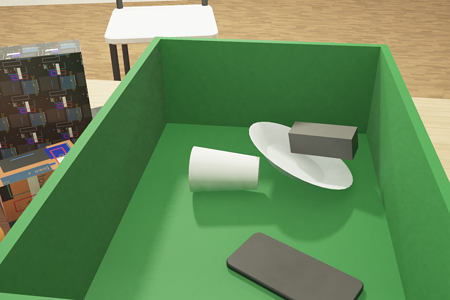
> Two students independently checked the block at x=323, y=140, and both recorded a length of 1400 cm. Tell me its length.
About 10.7 cm, going by the photo. Is 1400 cm a typo?
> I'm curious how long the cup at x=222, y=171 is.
~10.2 cm
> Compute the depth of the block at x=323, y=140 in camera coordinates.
~75.6 cm
